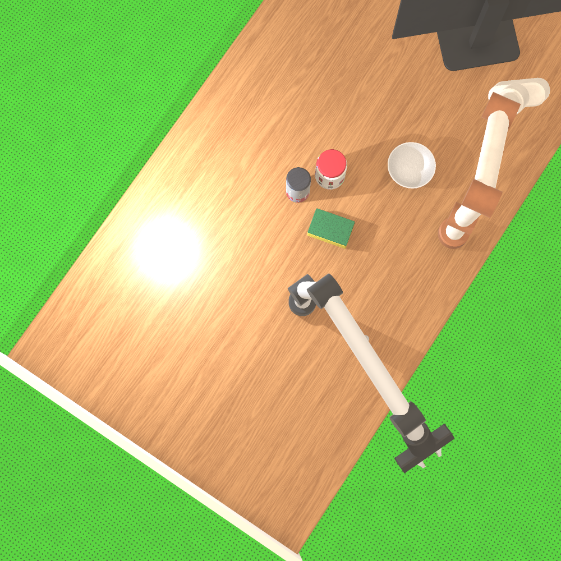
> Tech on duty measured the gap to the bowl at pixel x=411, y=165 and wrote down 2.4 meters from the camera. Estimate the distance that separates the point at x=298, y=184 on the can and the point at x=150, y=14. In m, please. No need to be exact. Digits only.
1.2
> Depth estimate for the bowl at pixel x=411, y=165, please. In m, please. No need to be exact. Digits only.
2.4
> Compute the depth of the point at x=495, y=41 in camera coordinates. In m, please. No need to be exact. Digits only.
2.5
